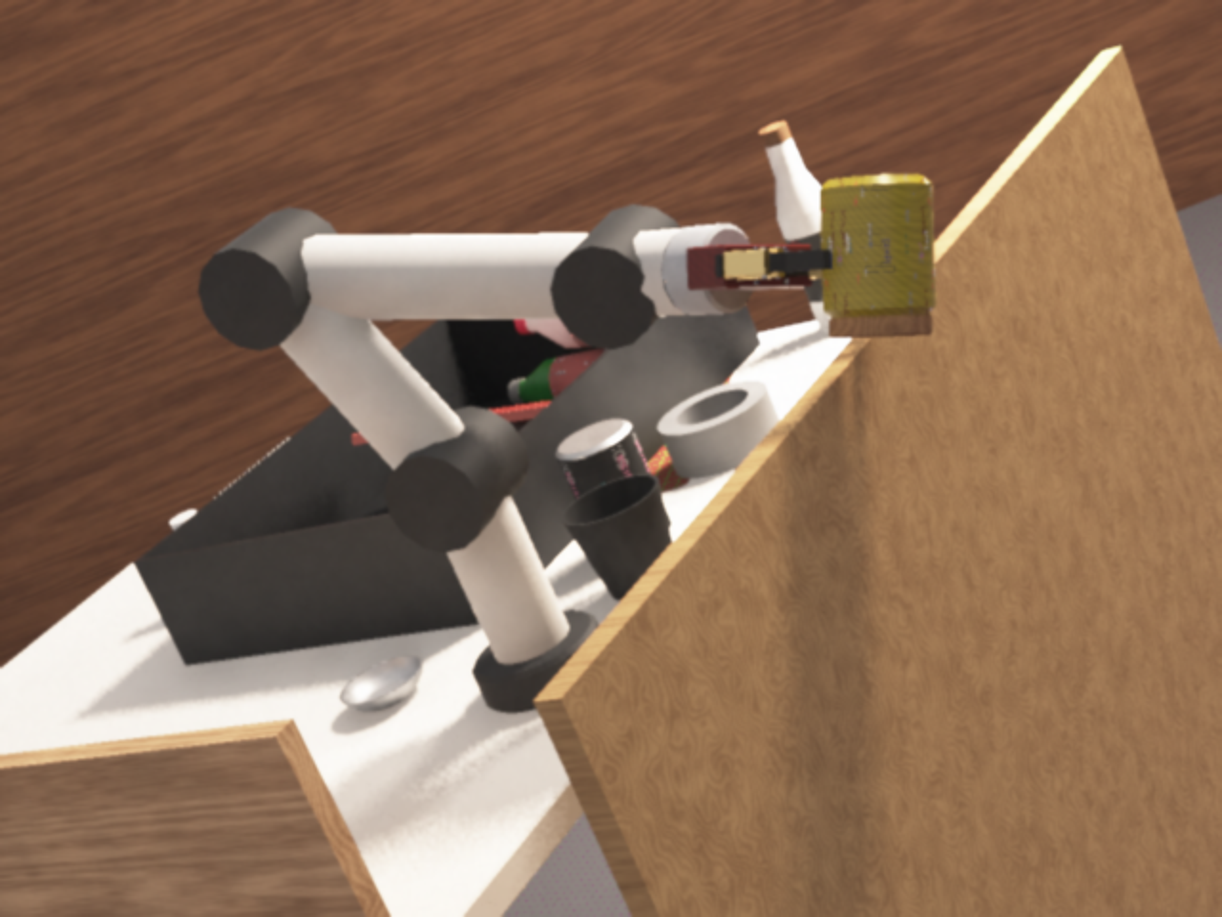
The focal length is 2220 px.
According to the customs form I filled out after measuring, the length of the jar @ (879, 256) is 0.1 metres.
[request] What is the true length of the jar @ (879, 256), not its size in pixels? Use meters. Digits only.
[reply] 0.1
